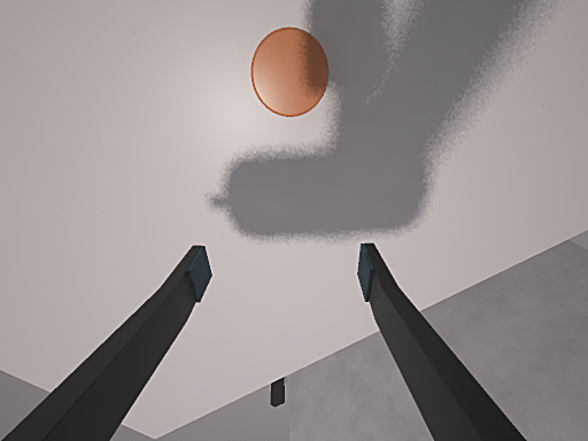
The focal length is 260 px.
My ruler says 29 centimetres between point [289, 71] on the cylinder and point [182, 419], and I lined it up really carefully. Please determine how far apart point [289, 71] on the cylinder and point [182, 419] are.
It comes to 29 centimetres.
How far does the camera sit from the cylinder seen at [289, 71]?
It's 9 centimetres away.
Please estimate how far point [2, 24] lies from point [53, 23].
I get 2 centimetres.
